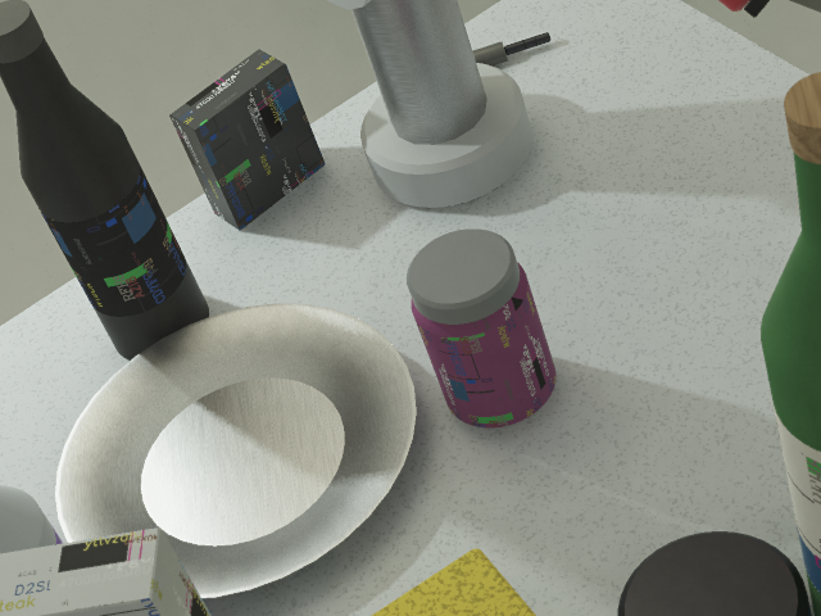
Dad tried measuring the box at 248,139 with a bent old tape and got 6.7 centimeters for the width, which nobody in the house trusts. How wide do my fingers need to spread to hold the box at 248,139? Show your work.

Distance ≈ 114.1 cm
Opposite edges: (198, 177), (301, 101)
Size in the image = sqrt((301 - 198)^2 + (177 - 101)^2) = 128 px
Focal length ≈ 1890 px
Actual size = distance * size in the image / focal length = 114.1 * 128 / 1890 = 7.7 cm
